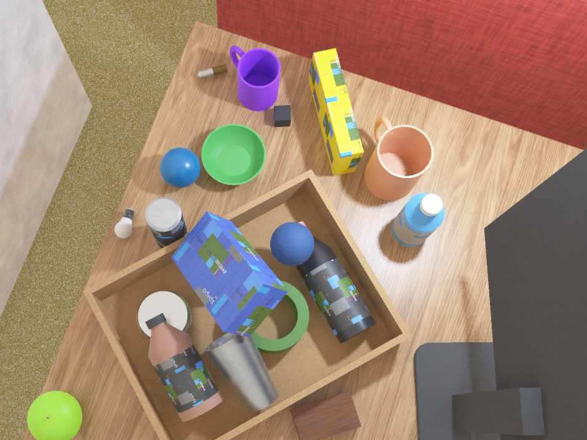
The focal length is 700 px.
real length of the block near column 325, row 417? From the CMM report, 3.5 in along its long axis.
3.5 in
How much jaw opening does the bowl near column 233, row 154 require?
3.8 in
